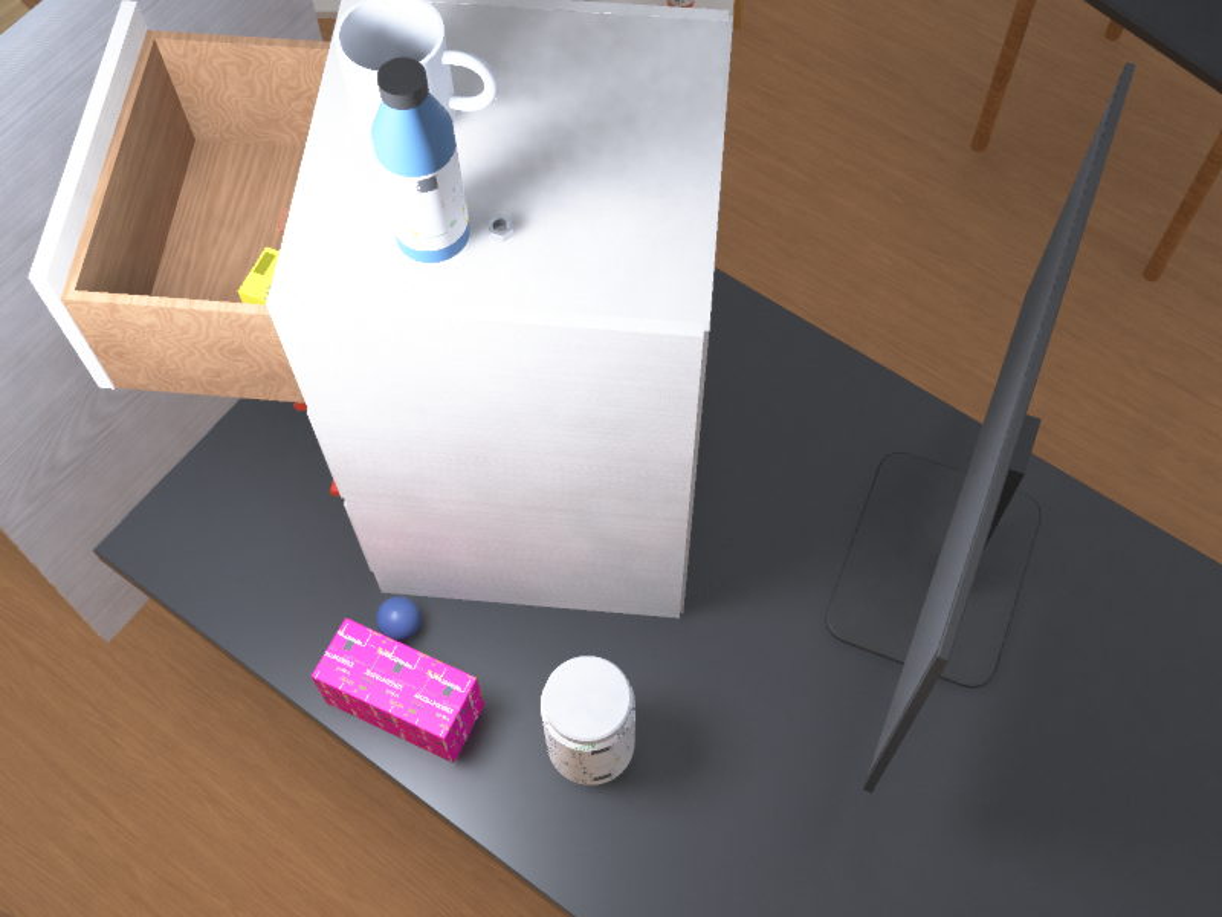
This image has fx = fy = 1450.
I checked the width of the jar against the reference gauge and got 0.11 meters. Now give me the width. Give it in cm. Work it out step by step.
True size = 11.0 cm, as given
So the width is 11.0 cm.
